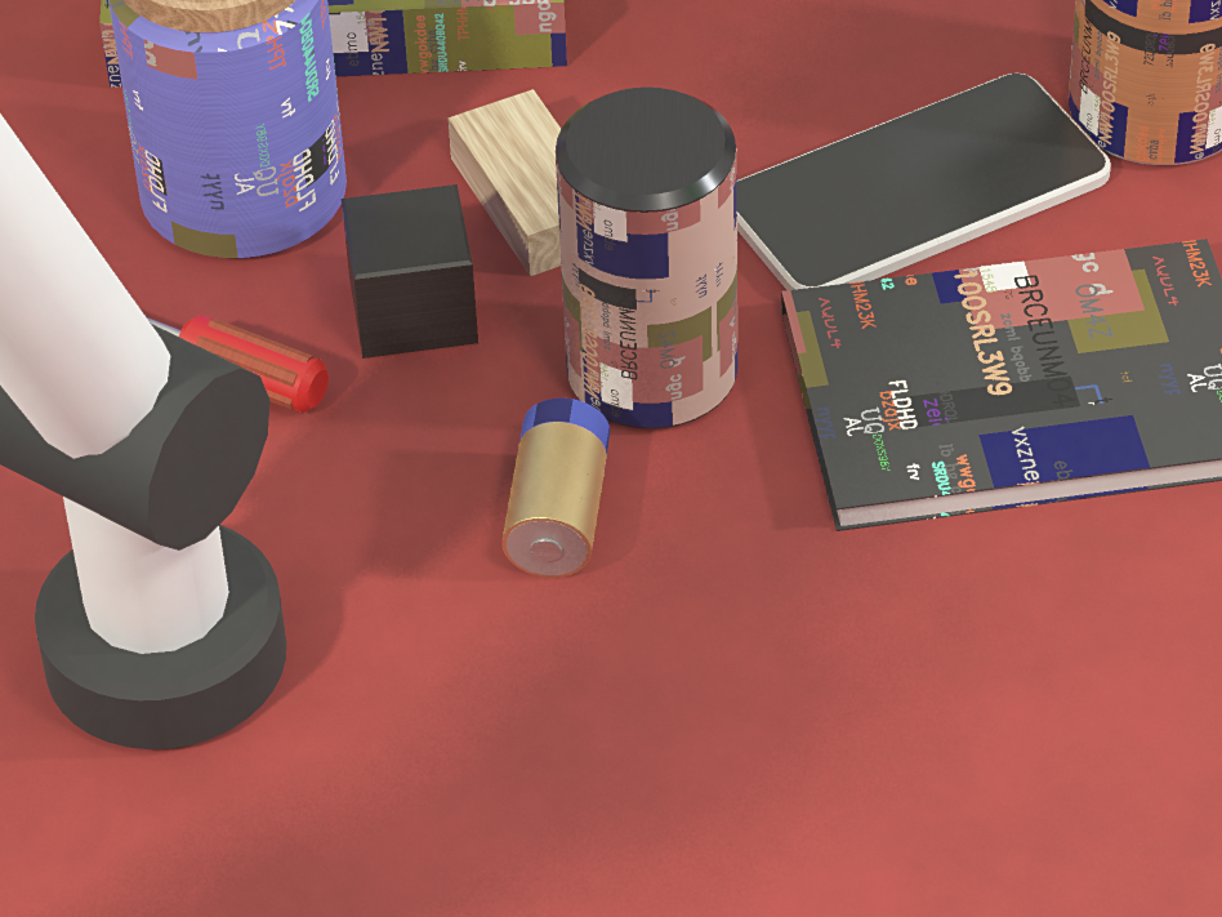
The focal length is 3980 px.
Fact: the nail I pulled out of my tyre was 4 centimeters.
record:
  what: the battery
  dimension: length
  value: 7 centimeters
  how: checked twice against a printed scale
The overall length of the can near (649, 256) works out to 14 centimeters.
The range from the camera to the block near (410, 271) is 155 centimeters.
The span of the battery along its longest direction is 7 centimeters.
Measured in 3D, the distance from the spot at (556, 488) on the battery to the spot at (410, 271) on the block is 12 centimeters.
